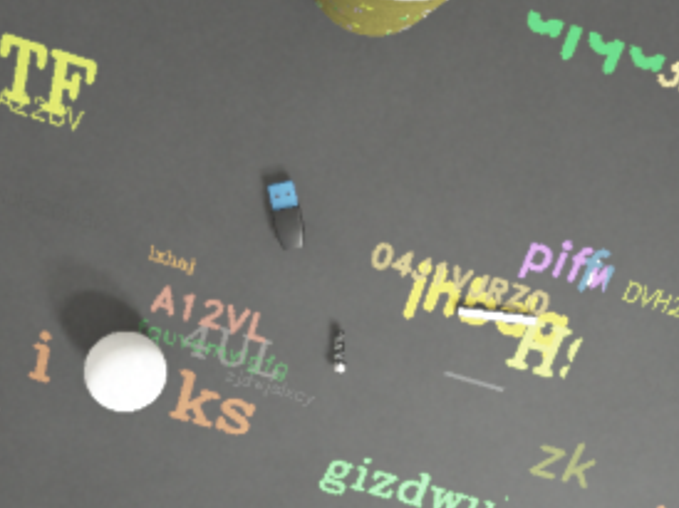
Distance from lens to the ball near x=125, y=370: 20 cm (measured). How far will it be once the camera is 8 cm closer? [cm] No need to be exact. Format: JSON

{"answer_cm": 12}

